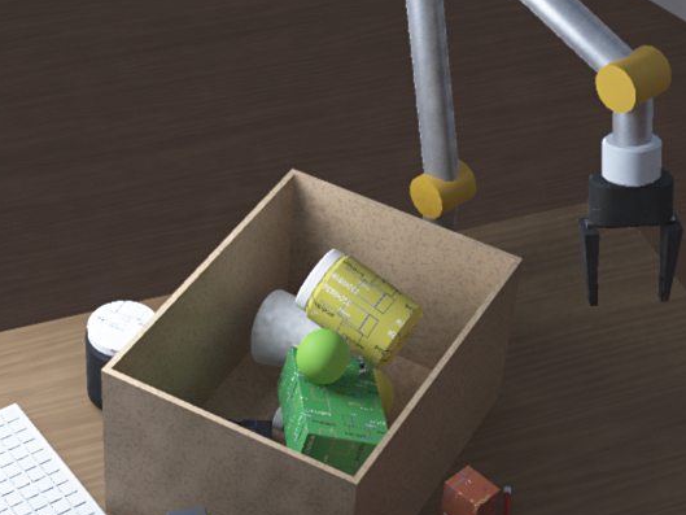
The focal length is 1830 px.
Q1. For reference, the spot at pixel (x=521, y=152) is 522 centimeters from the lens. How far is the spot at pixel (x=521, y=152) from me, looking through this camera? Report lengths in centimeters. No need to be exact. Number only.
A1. 522

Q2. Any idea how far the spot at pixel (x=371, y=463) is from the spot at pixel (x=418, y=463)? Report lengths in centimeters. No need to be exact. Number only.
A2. 22

